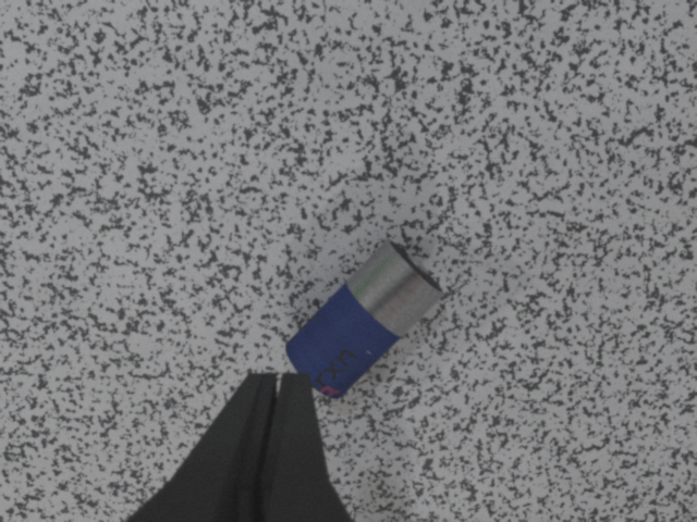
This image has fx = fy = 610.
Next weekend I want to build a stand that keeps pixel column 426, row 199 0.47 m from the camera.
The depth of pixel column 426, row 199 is 0.21 m.
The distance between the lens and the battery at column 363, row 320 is 0.19 m.
